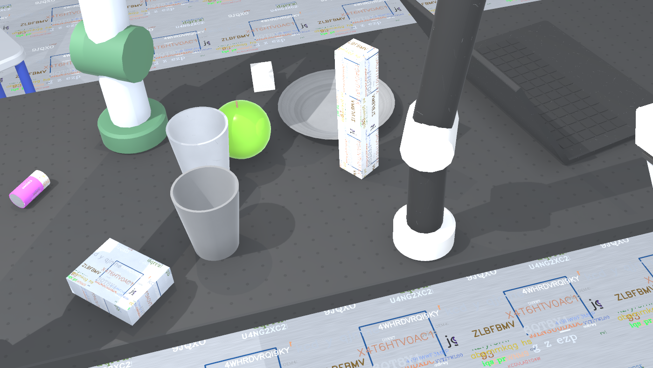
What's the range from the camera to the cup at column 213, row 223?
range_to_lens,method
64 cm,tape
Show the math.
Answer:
Distance ≈ 64.0 cm, as given
So the depth is 64.0 cm.
